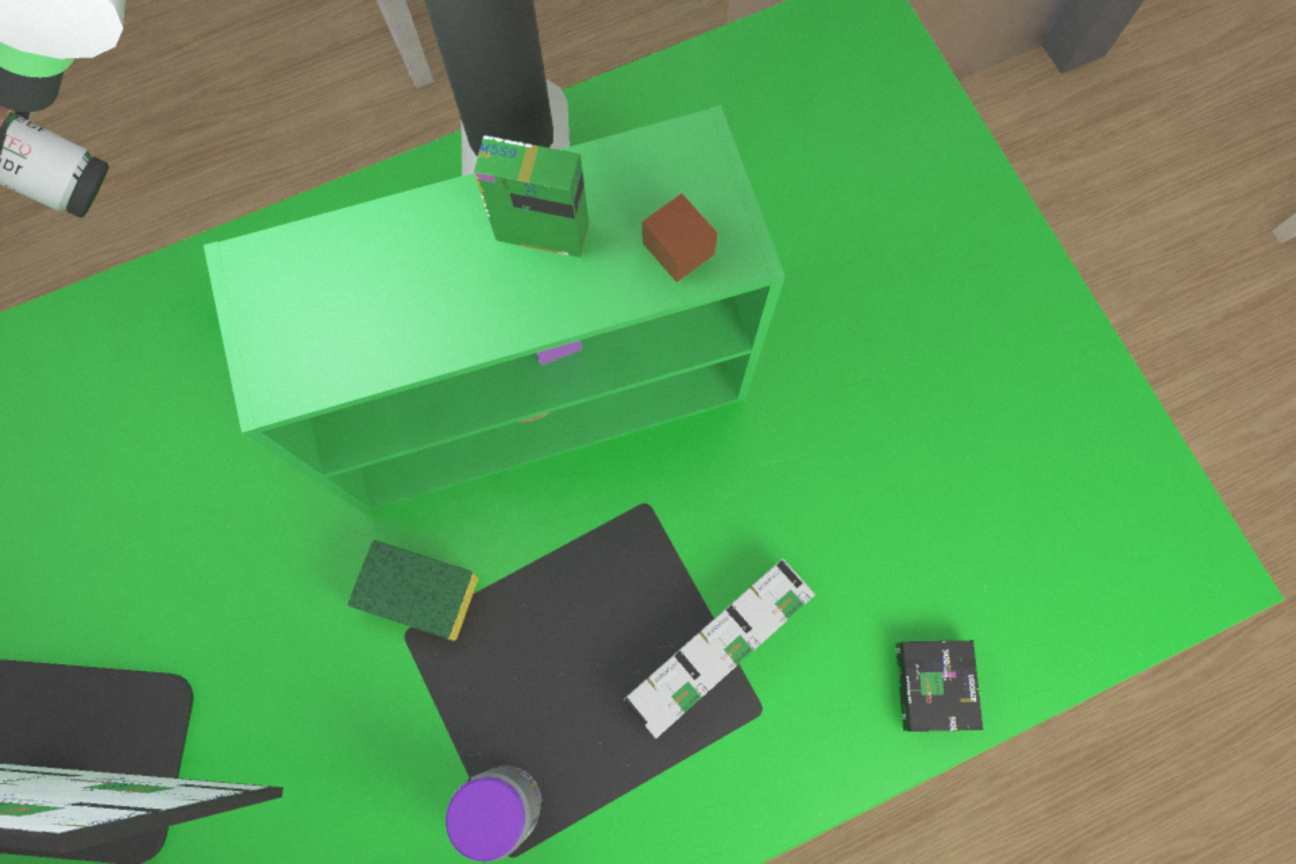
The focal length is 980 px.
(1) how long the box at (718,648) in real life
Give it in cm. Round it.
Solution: around 20 cm
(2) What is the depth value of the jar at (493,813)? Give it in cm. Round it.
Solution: That's 79 cm.
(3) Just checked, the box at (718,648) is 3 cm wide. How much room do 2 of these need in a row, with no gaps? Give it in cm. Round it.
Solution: It works out to 6 cm.
